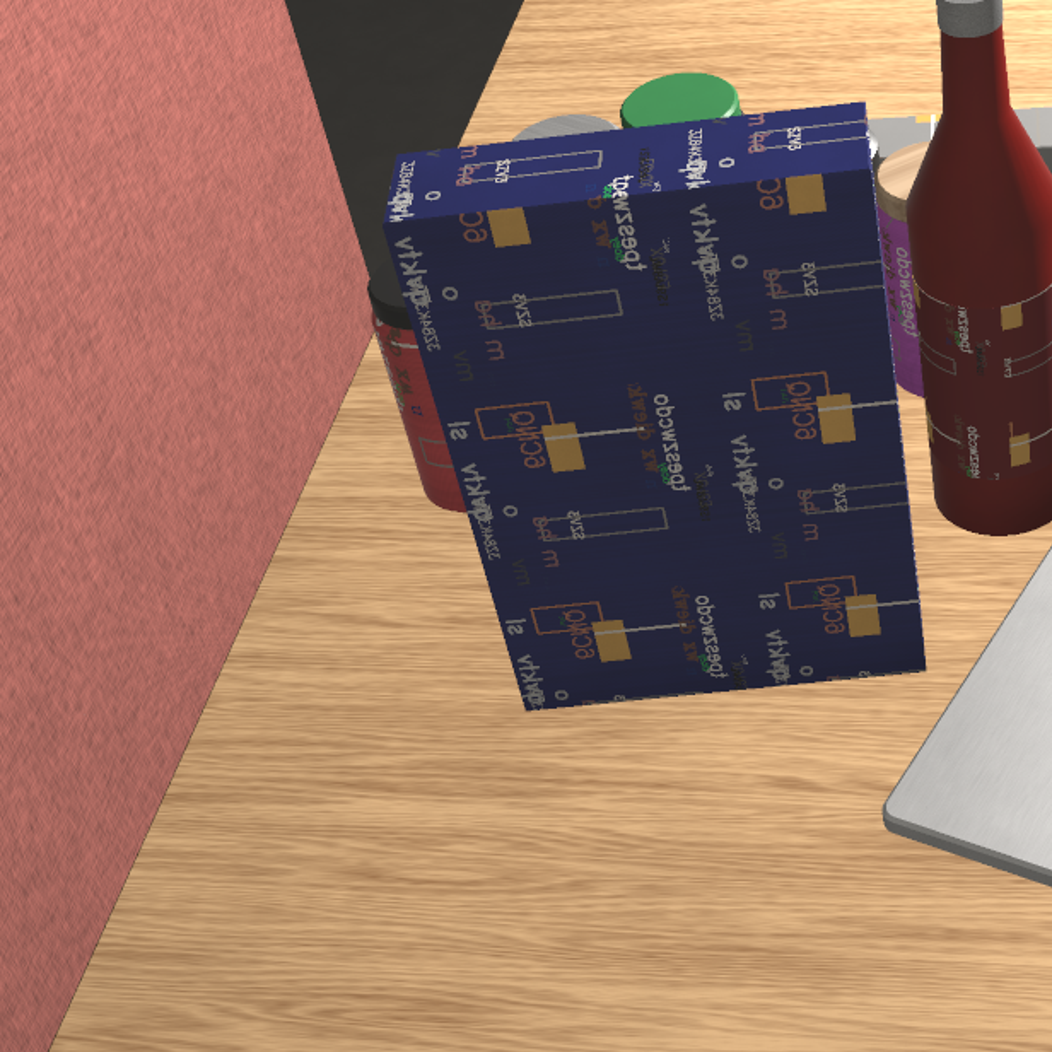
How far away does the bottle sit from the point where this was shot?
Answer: roughly 107 centimetres
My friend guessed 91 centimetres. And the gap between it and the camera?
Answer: roughly 107 centimetres
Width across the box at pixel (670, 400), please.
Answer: roughly 20 centimetres
